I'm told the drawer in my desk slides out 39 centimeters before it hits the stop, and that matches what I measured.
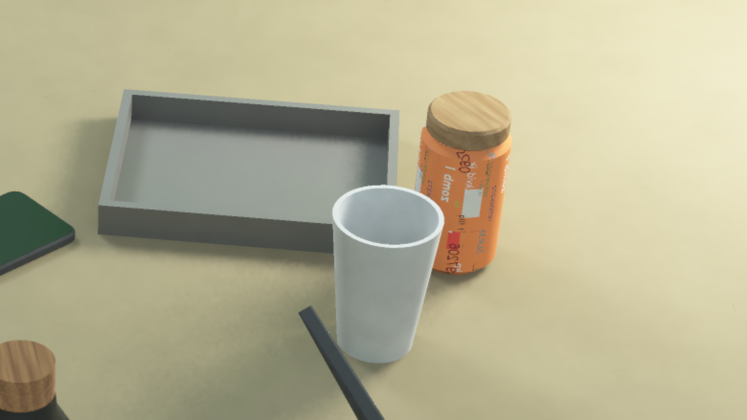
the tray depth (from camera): 167 centimeters
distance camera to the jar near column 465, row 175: 152 centimeters
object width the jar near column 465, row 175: 6 centimeters
